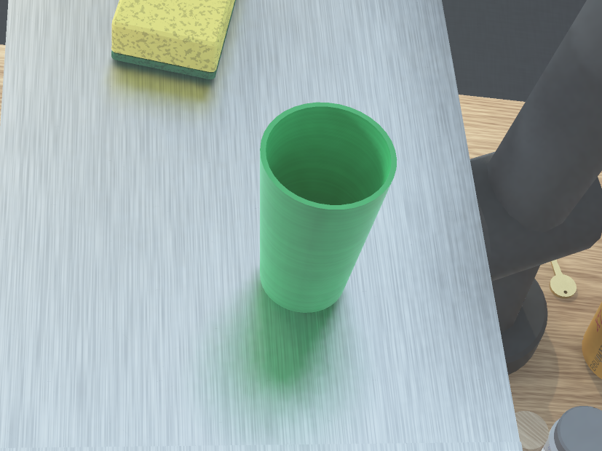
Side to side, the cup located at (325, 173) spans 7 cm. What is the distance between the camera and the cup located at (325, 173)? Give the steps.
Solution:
Actual span = 7.0 cm (as stated)
Edges: (260, 207), (380, 207)
Span in the image = 380 - 260 = 120 px
Focal length: about 1410 px
Depth = focal length * actual span / span in the image = 1410 * 7.0 / 120 = 82.2 cm
